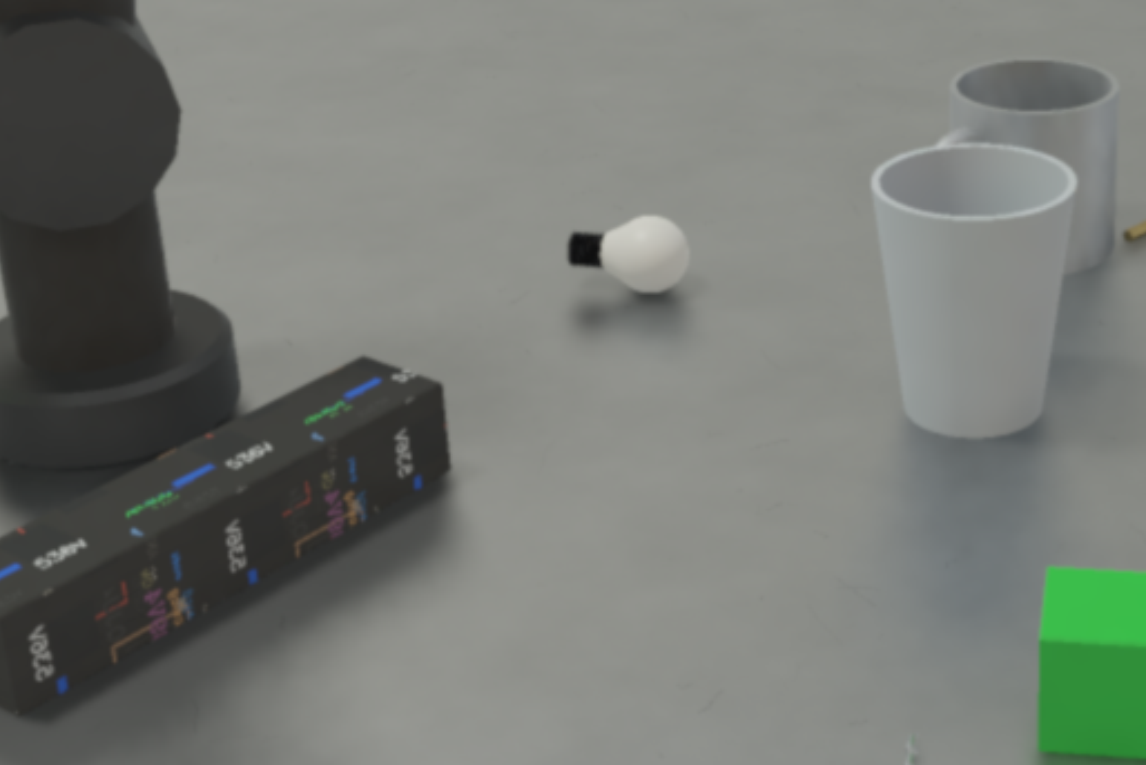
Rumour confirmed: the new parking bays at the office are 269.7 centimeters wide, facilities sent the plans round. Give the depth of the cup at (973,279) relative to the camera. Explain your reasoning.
Real size ≈ 12.0 cm
Endpoints: (974, 146), (974, 436)
Size in the image = 436 − 146 = 290 px
Focal length ≈ 2310 px
Depth = focal length × real size / size in the image = 2310 × 12.0 / 290 = 95.6 cm
